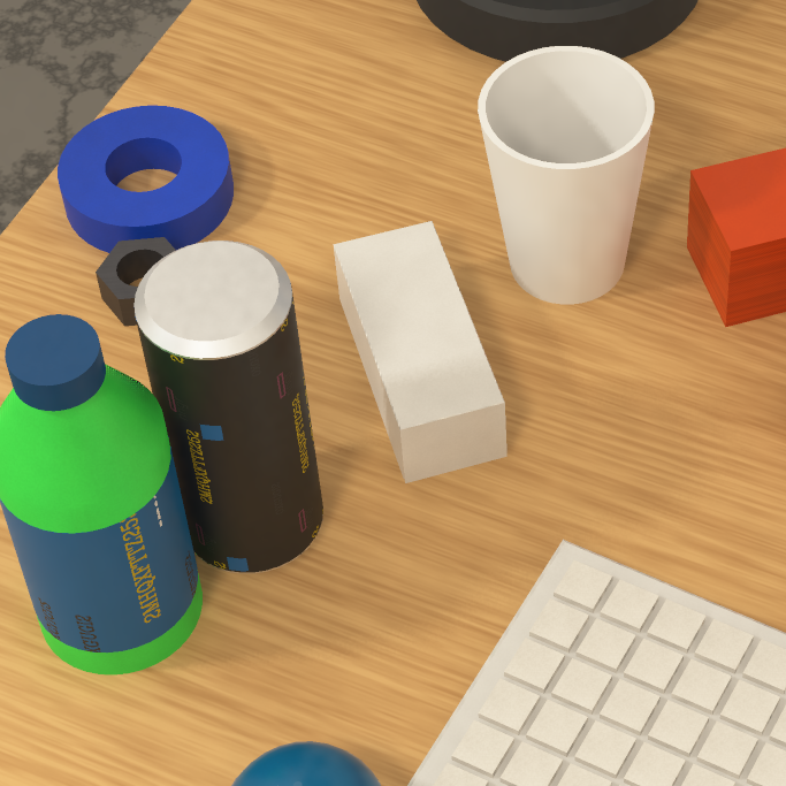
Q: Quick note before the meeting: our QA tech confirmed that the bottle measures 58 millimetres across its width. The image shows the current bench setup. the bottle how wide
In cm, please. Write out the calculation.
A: Physical span = 5.8 cm (your figure)
There's nothing to calculate: the width is 5.8 cm.
